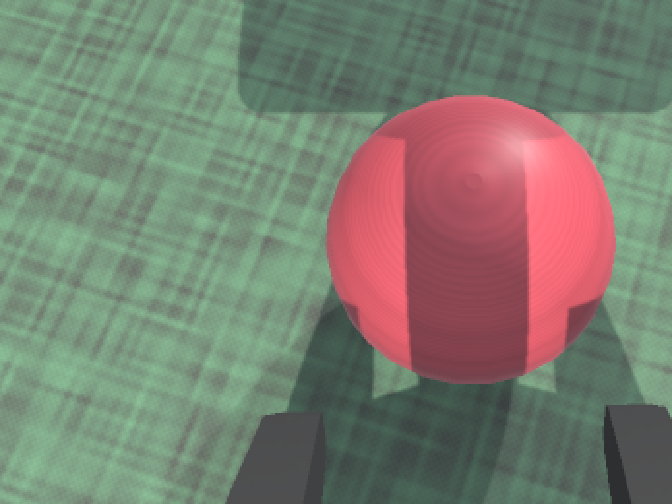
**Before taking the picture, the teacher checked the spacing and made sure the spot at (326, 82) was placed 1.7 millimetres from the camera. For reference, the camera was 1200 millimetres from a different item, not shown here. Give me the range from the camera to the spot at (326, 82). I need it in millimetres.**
1.7 millimetres can't be right. It looks like about 178 millimetres.

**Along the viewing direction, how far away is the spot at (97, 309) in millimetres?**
168 millimetres

